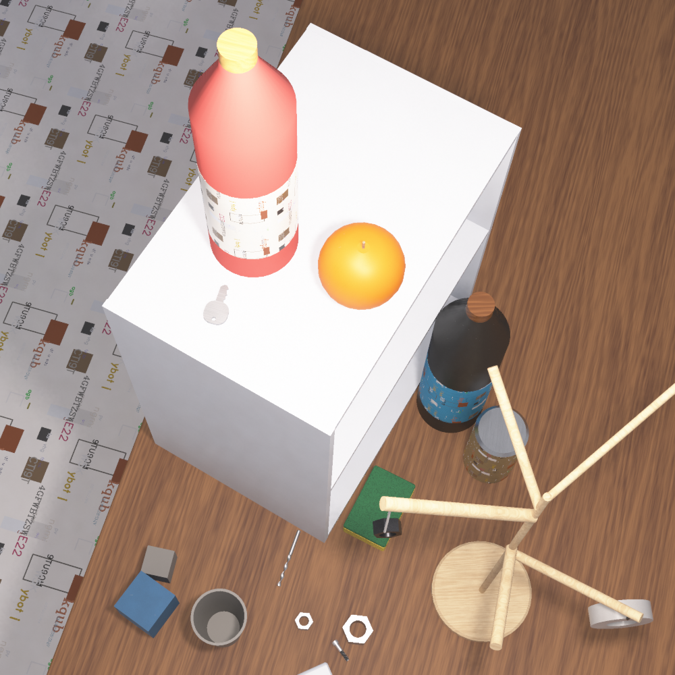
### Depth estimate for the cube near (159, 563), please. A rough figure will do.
145 centimetres

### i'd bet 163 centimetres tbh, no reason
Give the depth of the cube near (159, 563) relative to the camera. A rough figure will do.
145 centimetres

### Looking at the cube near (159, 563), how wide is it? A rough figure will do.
4 centimetres

